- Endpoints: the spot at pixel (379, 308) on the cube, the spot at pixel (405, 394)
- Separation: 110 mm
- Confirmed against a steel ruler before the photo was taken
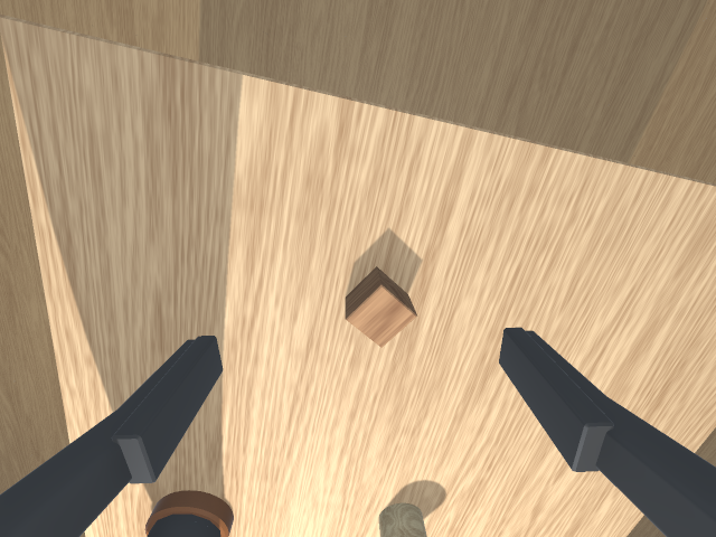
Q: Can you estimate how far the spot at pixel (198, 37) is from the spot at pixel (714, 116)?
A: A string stretched from the spot at pixel (714, 116) to the spot at pixel (198, 37) would measure 1284 mm.
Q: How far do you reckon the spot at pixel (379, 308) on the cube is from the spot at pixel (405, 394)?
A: Taking depth into account, the spot at pixel (379, 308) on the cube and the spot at pixel (405, 394) are 110 mm apart.
